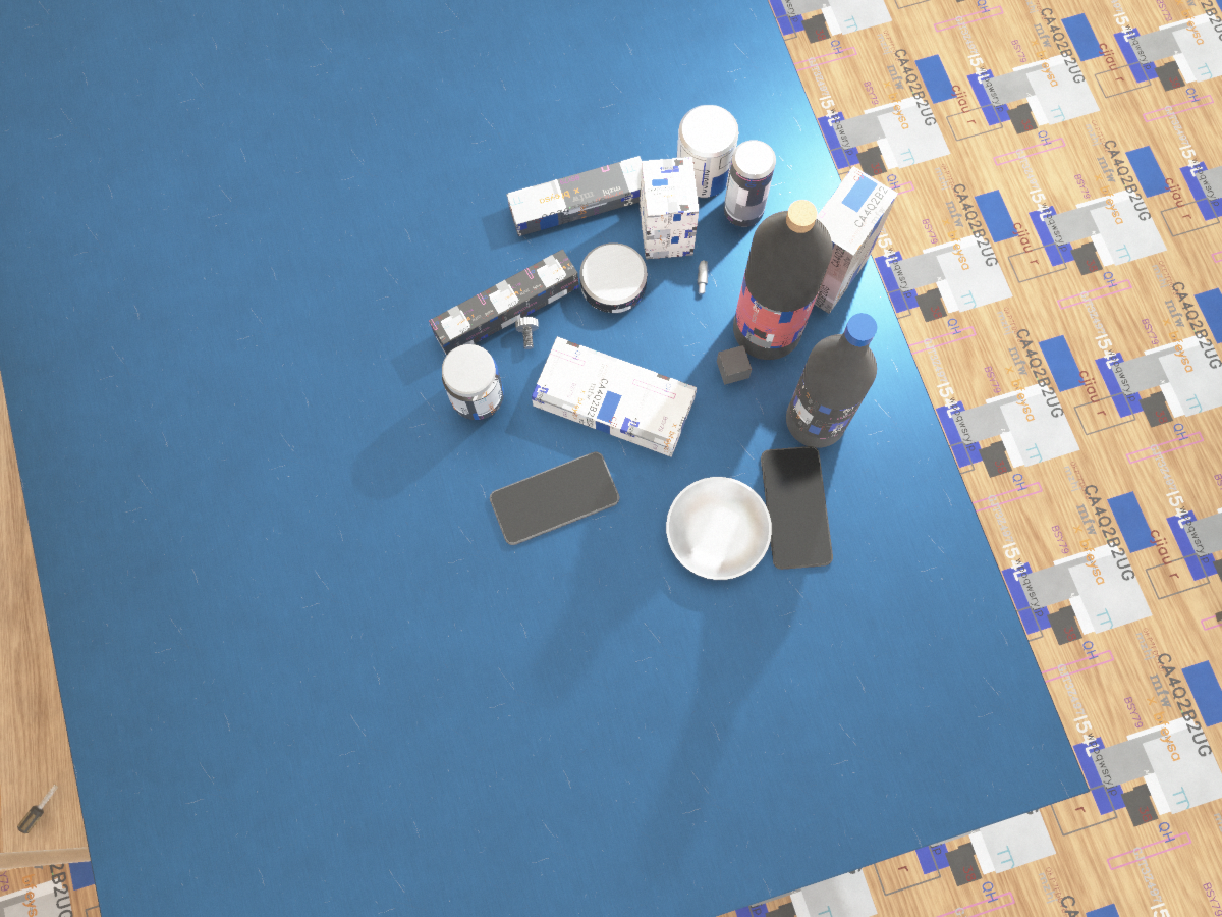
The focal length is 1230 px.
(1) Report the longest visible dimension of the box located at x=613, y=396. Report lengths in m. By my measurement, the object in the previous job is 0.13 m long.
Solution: 0.19 m.
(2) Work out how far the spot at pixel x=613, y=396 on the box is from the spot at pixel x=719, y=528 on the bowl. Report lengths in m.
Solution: 0.21 m.
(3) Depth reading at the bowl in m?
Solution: 1.48 m.
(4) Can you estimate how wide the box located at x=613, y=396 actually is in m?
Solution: 0.09 m.
